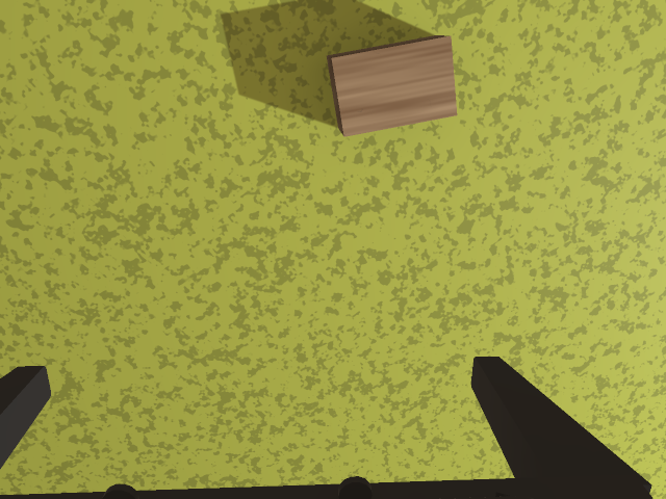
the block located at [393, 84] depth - 11.9 inches.
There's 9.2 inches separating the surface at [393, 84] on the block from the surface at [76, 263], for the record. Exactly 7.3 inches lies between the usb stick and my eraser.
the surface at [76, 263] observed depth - 14 inches.
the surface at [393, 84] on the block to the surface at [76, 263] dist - 9.2 inches.
